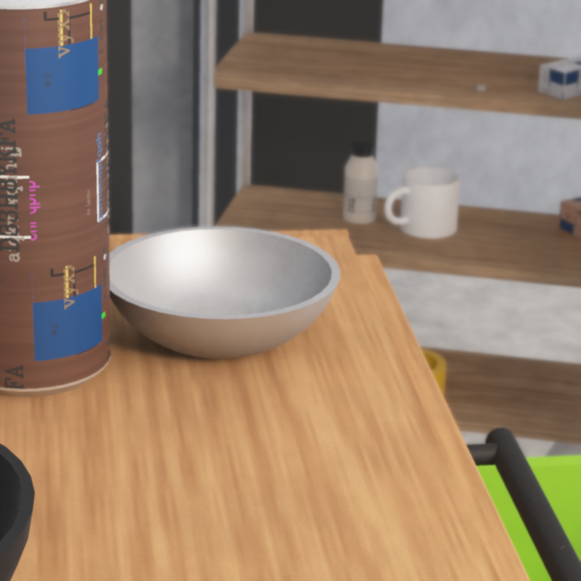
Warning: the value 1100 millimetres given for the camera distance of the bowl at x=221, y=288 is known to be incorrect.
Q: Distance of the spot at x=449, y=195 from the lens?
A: ~2466 millimetres.
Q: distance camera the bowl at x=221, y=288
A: ~657 millimetres.
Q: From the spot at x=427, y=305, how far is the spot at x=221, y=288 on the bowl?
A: ~2812 millimetres.
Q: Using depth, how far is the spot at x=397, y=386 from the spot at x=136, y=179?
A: ~2688 millimetres.
